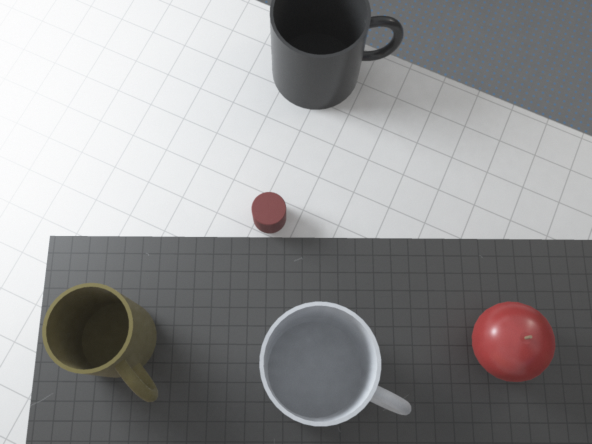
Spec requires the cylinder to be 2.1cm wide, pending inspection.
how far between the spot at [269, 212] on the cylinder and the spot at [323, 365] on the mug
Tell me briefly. Looks like 14.7cm.
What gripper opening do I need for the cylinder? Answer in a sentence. It measures about 3.2cm.
